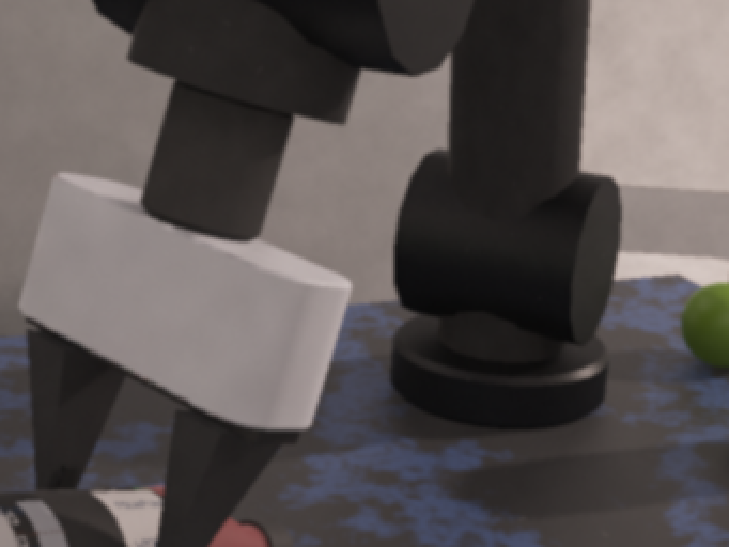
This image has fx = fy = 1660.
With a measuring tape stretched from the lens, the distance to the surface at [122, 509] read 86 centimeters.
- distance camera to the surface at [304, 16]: 78 centimeters
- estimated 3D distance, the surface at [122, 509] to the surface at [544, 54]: 61 centimeters
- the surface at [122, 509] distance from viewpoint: 86 centimeters
